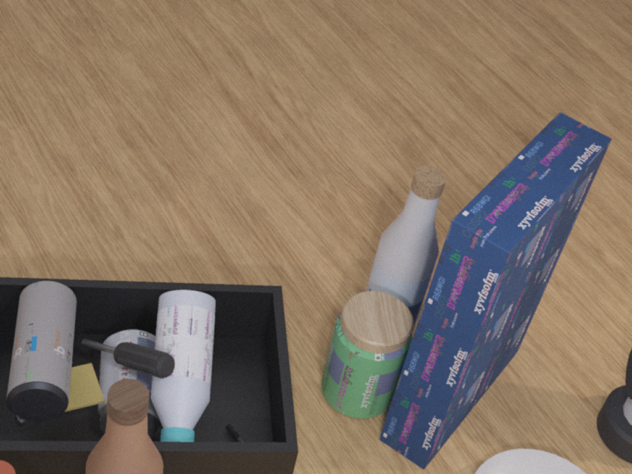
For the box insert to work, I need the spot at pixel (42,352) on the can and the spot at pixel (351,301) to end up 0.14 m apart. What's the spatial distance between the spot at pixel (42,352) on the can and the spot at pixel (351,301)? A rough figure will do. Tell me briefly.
roughly 0.29 m
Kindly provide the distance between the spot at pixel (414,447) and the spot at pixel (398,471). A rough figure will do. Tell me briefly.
I'd say 0.03 m.
